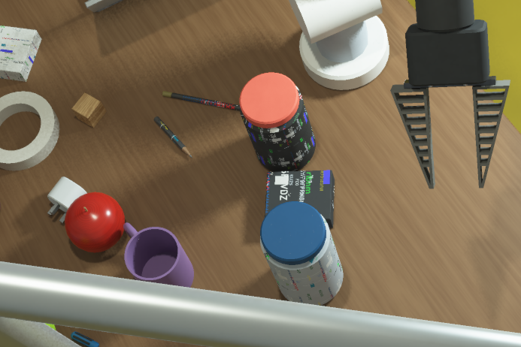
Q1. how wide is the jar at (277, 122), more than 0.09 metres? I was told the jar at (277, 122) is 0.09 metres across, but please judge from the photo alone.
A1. no

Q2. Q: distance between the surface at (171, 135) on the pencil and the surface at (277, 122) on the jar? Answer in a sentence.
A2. The segment joining the surface at (171, 135) on the pencil and the surface at (277, 122) on the jar has a length of 0.22 metres.

